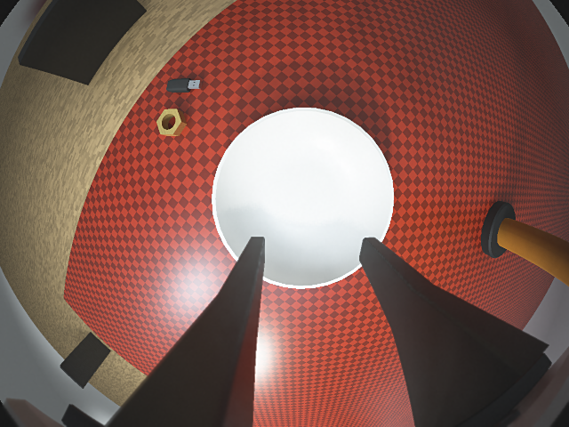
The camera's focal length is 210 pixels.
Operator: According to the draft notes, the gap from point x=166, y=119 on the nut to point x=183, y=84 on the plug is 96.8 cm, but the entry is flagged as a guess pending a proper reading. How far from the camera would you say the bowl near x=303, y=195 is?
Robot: The camera is 19.9 cm from the bowl near x=303, y=195.
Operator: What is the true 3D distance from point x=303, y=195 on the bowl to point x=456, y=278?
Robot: I'd say 26.8 cm.
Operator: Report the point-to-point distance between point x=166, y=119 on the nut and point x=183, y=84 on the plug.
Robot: Around 3.9 cm.
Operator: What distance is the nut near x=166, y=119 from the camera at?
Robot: Close to 17.7 cm.
